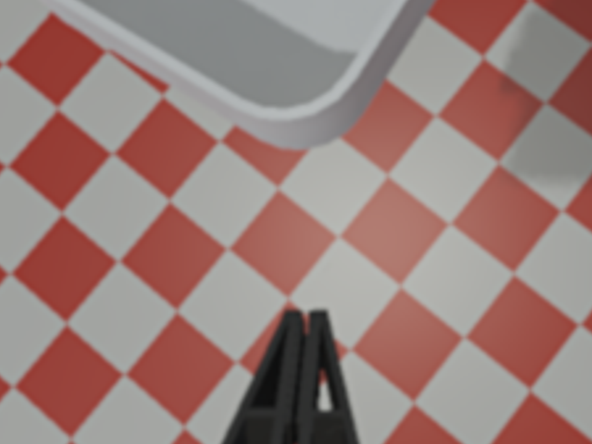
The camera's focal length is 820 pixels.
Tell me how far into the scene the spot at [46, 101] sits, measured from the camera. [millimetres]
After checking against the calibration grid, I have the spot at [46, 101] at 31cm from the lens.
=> 310 mm.
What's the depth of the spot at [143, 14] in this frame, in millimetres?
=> Depth: 305 mm.
